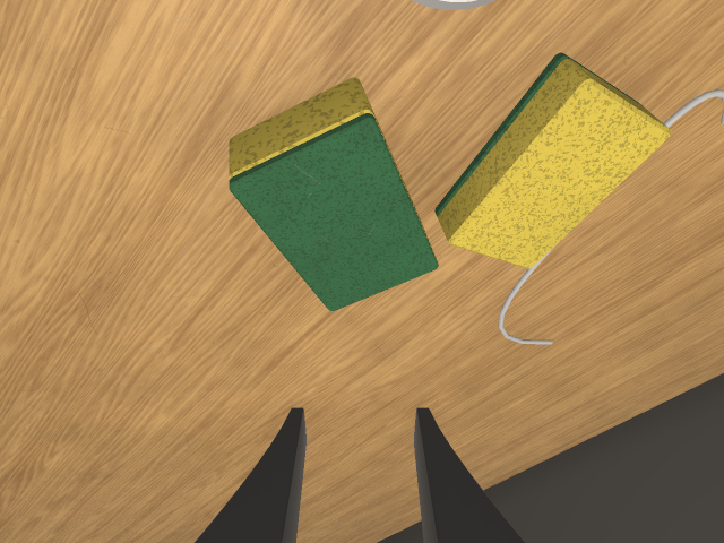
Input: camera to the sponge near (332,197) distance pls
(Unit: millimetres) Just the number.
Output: 225
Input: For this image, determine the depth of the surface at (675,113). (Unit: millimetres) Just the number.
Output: 275
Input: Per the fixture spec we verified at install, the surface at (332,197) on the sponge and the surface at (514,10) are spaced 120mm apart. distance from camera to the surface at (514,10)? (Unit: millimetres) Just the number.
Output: 218
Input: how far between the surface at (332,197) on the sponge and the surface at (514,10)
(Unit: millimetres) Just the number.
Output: 120
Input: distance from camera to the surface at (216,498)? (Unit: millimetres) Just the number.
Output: 588
